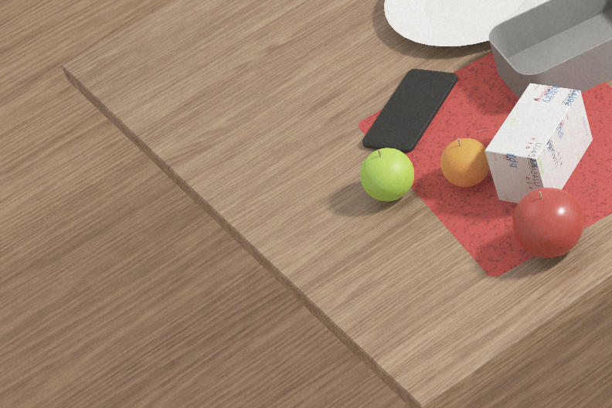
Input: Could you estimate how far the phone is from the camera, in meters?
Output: I'd estimate 2.52 m.
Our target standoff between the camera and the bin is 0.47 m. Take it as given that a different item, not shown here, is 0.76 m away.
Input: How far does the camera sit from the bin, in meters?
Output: The bin sits about 2.57 m away.
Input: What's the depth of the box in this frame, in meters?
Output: 2.31 m.
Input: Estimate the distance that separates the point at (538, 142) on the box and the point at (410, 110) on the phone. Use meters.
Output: About 0.27 m, straight-line.
